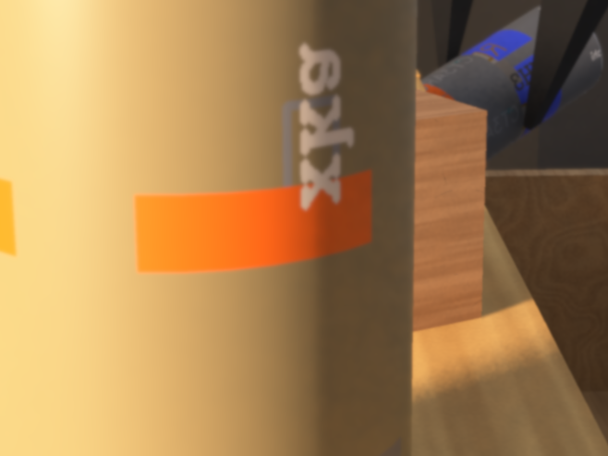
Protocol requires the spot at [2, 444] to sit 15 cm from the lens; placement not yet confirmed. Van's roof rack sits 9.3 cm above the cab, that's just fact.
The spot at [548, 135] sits 162.3 cm from the camera.
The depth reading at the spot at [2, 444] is 17.2 cm.
